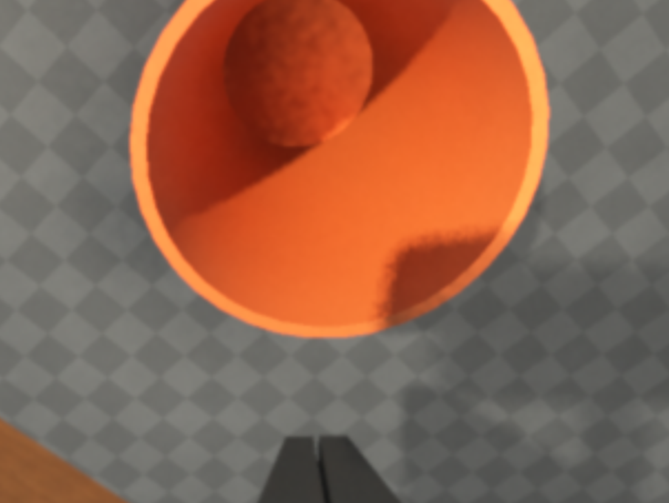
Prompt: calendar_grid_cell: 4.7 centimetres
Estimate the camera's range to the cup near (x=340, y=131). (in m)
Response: ~0.241 metres

